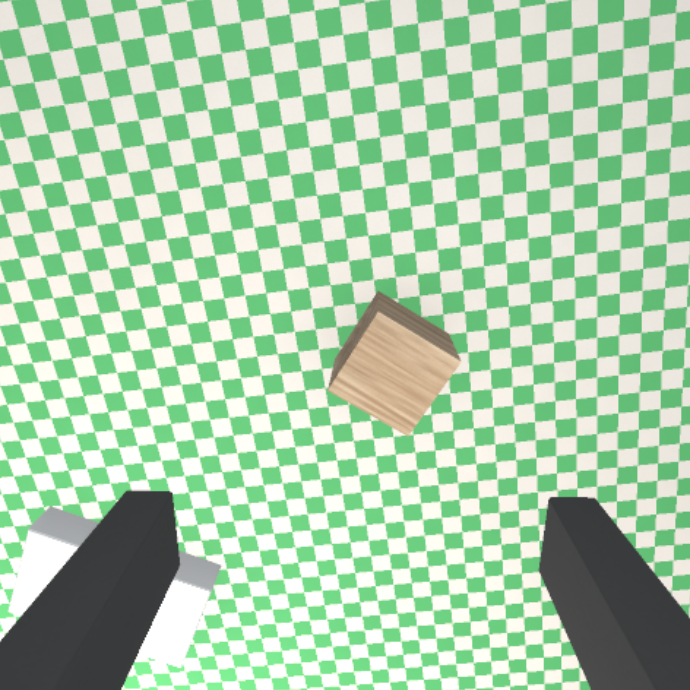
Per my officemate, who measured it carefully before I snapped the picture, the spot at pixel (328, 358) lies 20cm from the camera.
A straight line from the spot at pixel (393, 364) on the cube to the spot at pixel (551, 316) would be 6.6cm long.
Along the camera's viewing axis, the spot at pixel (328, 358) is 20cm out.
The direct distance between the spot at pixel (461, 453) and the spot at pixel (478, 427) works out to 1.3cm.
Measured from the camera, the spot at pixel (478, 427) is 20.5cm away.
